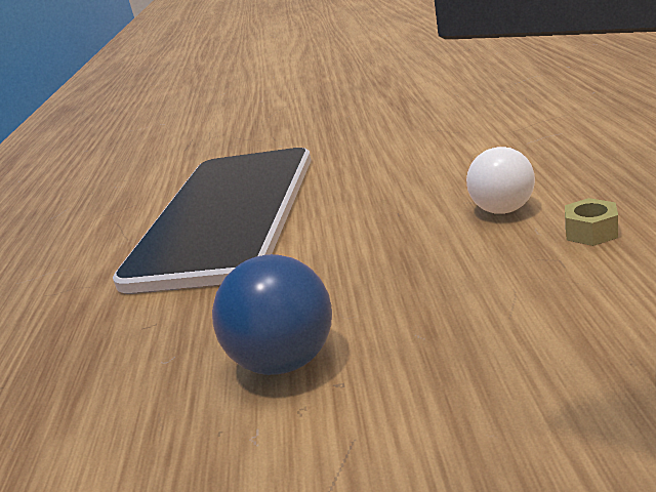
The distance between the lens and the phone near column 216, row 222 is 34 centimetres.
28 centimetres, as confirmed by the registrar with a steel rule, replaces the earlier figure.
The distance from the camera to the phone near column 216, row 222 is 28 centimetres.
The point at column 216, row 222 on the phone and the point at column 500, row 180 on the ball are 11 centimetres apart.
